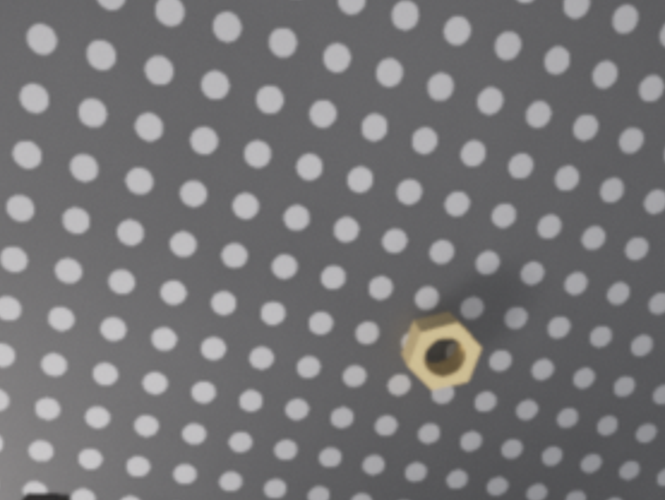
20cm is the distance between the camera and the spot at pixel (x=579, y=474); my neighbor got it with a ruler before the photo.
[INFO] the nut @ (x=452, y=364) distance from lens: 18.3cm
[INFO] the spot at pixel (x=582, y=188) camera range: 17.9cm
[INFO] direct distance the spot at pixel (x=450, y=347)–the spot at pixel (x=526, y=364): 2.1cm
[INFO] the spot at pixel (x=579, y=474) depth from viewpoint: 20cm
